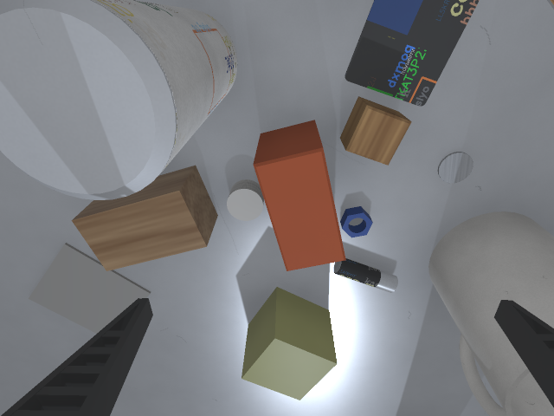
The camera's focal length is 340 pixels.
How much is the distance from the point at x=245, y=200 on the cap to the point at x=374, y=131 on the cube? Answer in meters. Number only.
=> 0.094
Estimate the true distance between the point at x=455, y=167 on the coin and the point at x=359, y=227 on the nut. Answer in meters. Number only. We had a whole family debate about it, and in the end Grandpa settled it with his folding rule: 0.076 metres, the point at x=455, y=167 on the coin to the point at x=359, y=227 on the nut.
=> 0.076
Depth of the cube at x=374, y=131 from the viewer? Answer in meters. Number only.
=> 0.19
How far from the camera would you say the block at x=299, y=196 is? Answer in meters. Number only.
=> 0.178
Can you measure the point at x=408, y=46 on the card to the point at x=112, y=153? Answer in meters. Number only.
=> 0.177
